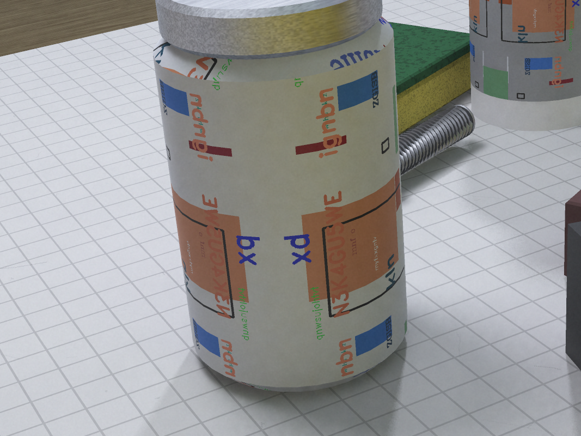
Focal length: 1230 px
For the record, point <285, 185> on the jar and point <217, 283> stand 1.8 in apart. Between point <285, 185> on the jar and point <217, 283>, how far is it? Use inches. 1.8 in
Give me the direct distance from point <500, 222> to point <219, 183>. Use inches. approx. 6.9 in
